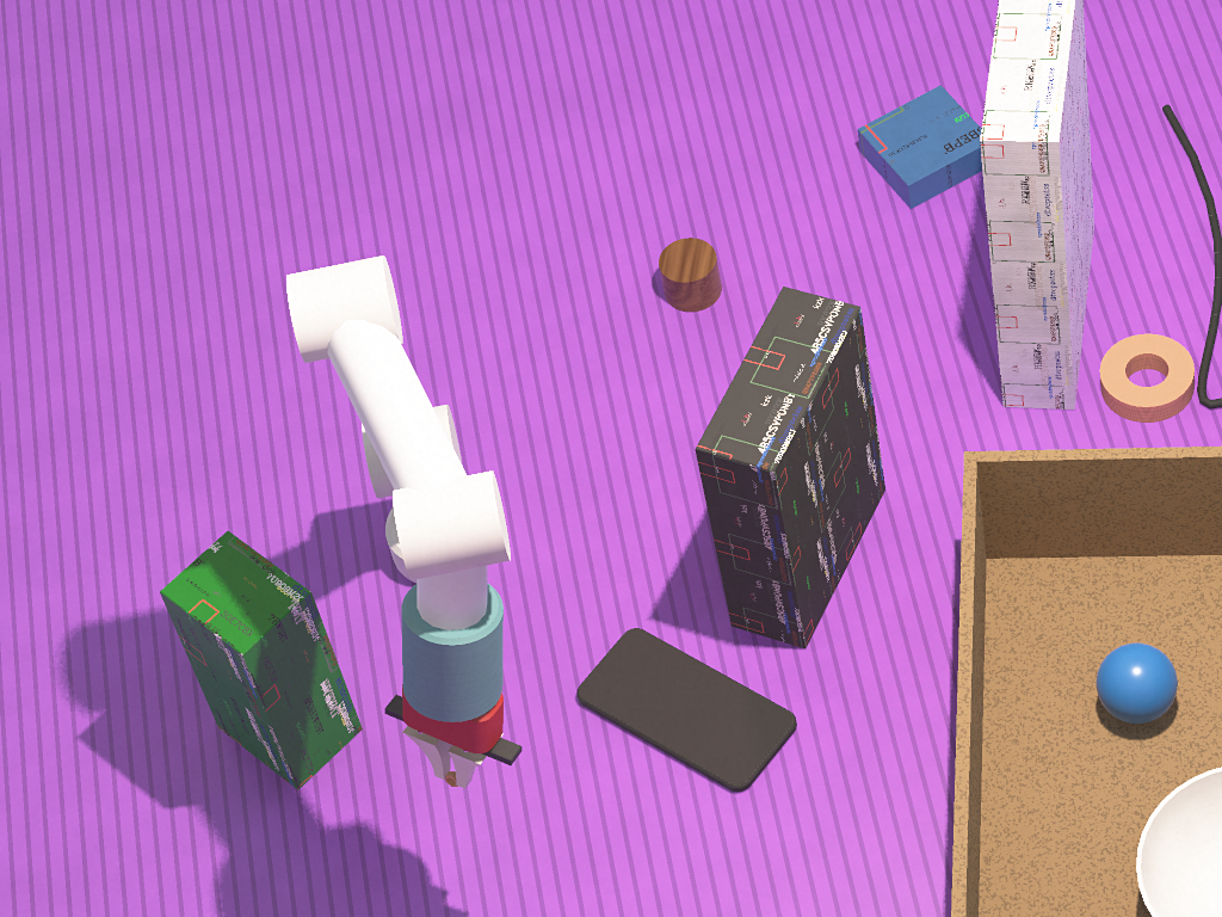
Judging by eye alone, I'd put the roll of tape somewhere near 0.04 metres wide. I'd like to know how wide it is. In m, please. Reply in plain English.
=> The roll of tape has a width of 0.07 metres.
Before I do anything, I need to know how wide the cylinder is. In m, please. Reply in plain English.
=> The width across the cylinder works out to 0.04 metres.
